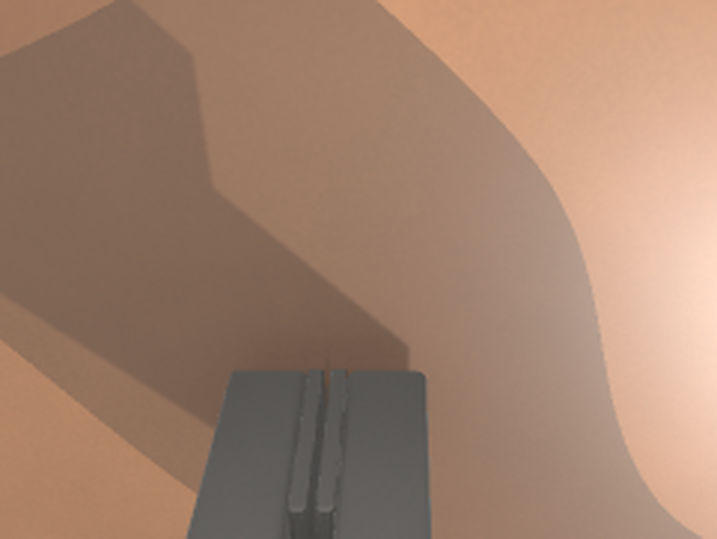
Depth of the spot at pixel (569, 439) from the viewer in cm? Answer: 11.7
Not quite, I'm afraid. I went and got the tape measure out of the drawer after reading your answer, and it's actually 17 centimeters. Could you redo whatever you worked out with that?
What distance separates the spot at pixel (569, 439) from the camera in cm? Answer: 17
